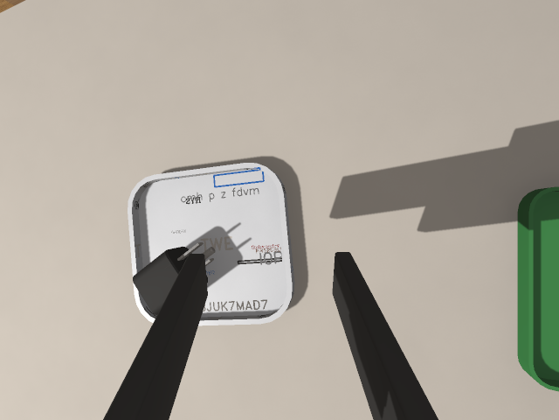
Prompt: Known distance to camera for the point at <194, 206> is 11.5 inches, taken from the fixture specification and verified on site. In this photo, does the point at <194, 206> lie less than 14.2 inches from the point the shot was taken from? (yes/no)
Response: Yes.

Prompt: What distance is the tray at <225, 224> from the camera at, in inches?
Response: 11.3

